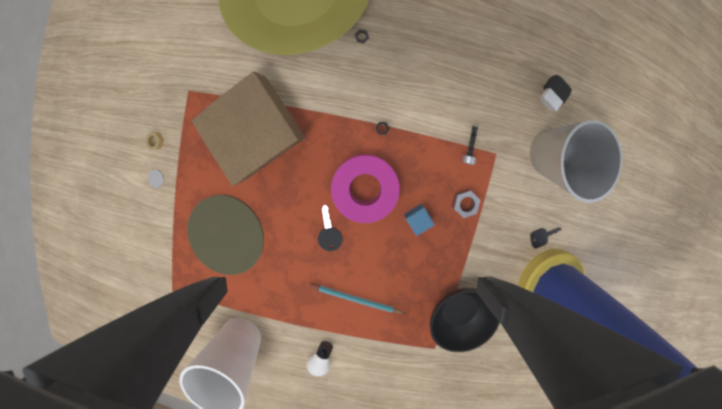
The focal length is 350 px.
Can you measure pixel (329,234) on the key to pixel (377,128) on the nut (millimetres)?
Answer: 123 millimetres
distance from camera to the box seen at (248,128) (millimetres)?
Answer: 300 millimetres
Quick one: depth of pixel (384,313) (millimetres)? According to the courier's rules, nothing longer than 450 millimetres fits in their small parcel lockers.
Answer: 390 millimetres
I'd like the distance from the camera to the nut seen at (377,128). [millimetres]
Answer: 337 millimetres
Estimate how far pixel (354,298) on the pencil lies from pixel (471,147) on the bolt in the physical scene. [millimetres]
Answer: 207 millimetres
